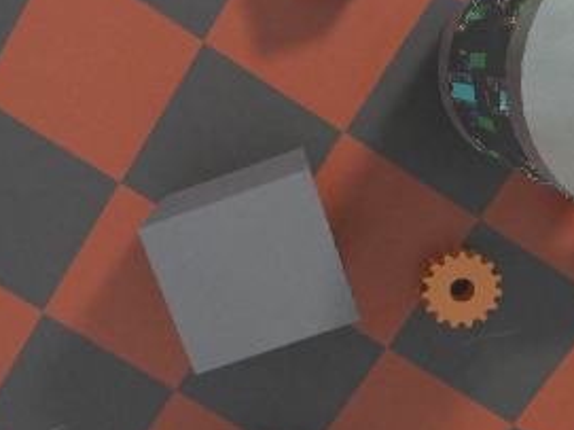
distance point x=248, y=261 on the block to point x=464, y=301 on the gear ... 0.08 m.
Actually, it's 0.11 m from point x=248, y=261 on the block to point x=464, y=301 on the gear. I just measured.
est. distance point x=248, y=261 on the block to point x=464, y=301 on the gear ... 0.11 m.
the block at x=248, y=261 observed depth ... 0.29 m.
